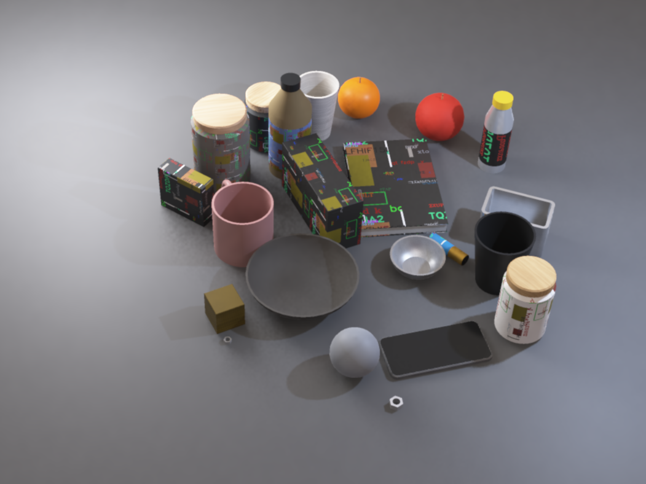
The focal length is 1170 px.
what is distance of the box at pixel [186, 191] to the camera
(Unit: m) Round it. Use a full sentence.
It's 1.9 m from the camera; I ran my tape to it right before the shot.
The box at pixel [186, 191] is at a depth of 1.9 m.
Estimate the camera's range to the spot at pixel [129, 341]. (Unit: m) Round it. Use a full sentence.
The distance between the lens and the spot at pixel [129, 341] is 1.8 m.
